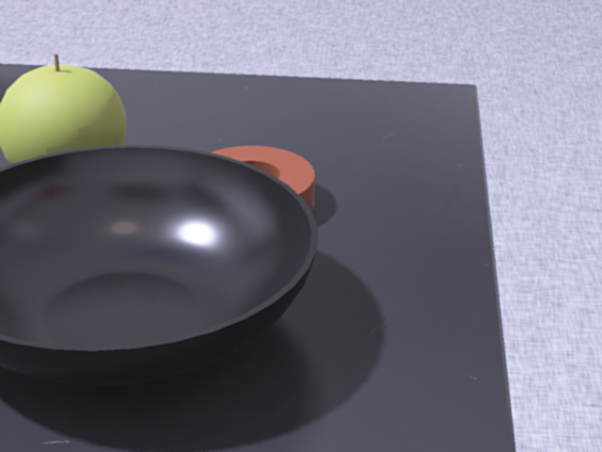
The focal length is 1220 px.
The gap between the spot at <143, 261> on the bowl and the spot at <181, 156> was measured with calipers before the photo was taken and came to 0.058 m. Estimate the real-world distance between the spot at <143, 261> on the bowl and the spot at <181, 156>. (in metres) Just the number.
0.058
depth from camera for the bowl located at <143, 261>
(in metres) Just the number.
0.616
